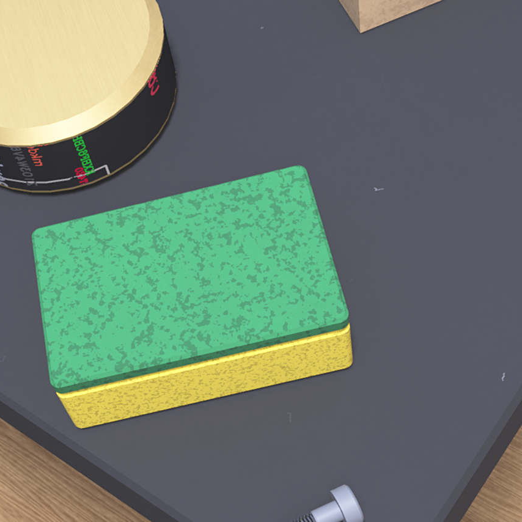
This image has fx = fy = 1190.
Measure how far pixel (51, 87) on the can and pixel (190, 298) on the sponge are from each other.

0.095 metres

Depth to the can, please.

0.394 metres

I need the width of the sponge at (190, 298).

0.087 metres

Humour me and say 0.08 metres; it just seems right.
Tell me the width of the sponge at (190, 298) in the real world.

0.087 metres

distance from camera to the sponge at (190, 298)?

0.345 metres

